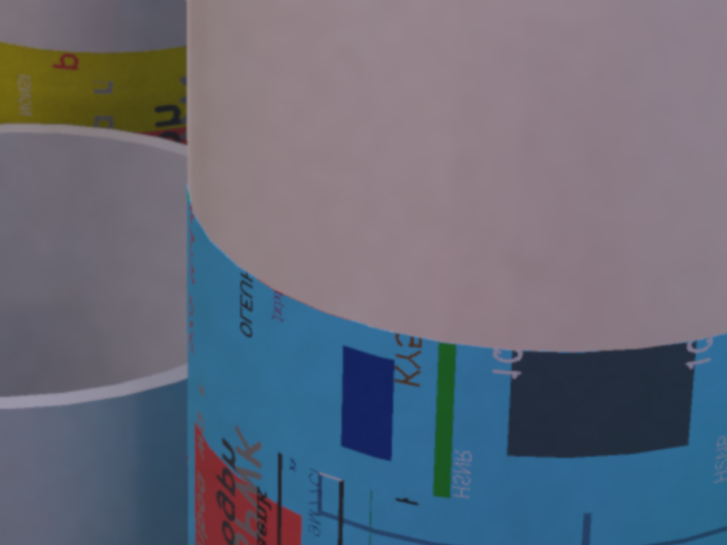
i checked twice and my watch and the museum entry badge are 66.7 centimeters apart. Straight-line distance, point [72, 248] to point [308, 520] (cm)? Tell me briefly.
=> My estimate is 14.4 centimeters.
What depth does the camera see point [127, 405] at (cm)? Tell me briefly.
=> Point [127, 405] sits about 39 centimeters away.
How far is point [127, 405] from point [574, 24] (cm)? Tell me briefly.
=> 11.7 centimeters
